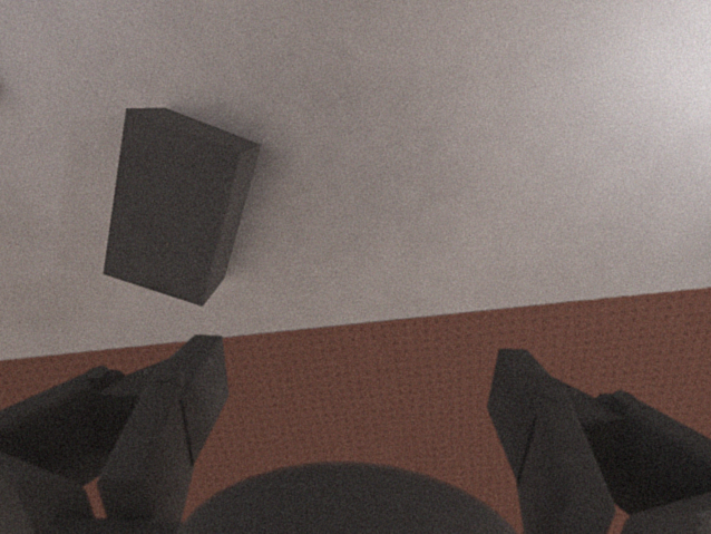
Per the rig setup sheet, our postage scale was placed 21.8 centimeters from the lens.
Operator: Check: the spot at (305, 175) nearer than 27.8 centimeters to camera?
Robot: Yes.
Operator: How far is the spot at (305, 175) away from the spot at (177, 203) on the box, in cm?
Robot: Approx. 7.3 centimeters.
